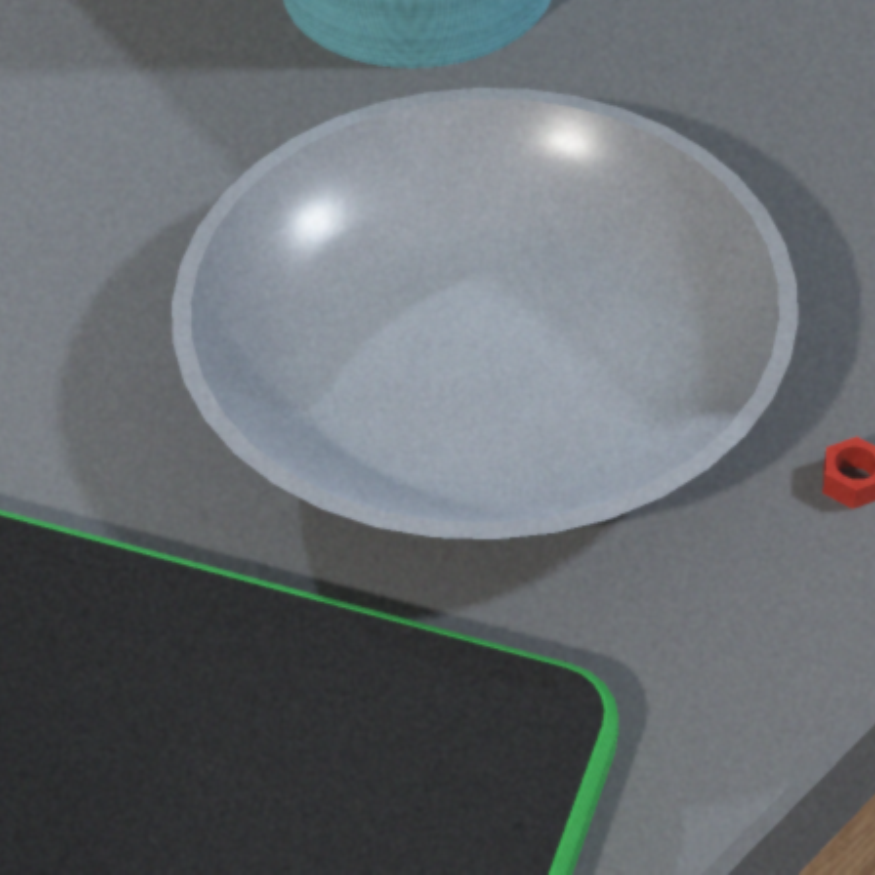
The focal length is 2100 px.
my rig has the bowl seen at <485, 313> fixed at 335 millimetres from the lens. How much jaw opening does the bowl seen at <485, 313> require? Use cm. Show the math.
Distance = 33.5 cm (given)
Endpoints: (172, 314), (797, 314)
Apparent size = 797 - 172 = 625 px
True size = distance * apparent size / focal length = 33.5 * 625 / 2100 = 10.0 cm
